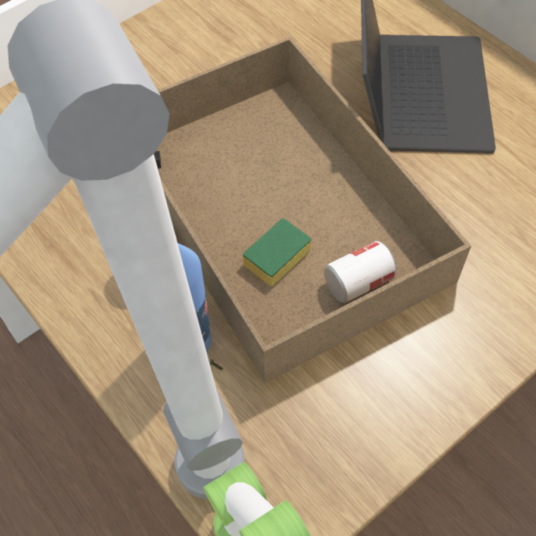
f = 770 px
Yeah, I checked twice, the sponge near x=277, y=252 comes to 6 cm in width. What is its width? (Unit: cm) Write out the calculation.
True size ≈ 6.0 cm (your figure)
No estimate is needed, so the answer is 6.0 cm.
